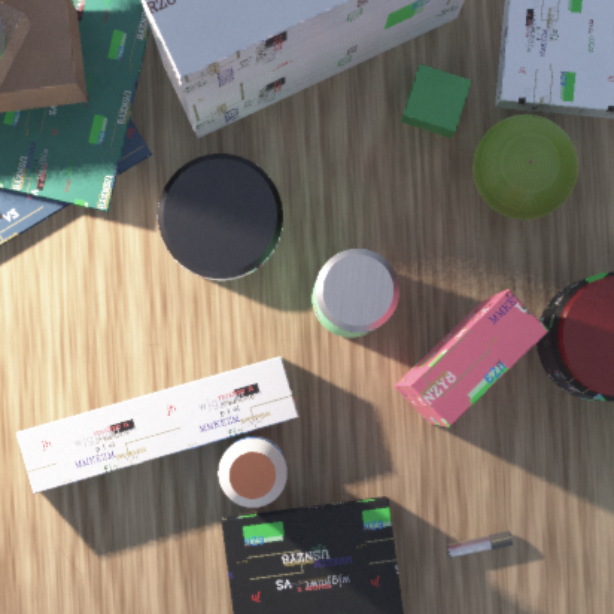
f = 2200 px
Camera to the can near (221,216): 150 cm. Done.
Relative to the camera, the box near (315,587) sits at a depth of 149 cm.
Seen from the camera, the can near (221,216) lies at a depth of 150 cm.
